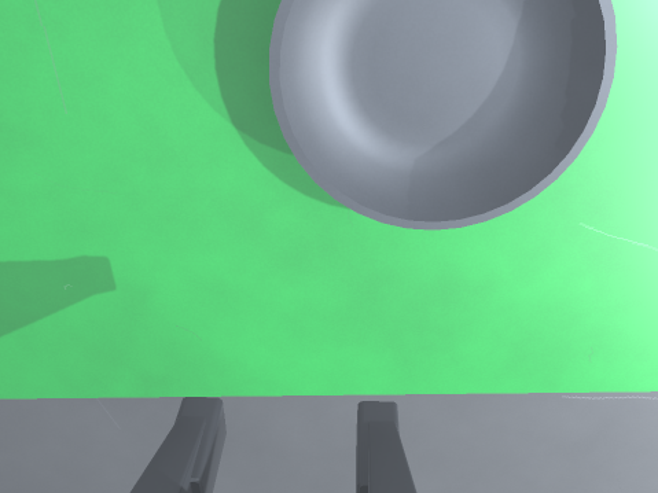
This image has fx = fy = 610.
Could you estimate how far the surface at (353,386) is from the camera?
The depth is 25.3 cm.

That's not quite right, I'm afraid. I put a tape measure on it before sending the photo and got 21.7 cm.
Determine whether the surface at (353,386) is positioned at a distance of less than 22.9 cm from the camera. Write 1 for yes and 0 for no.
1

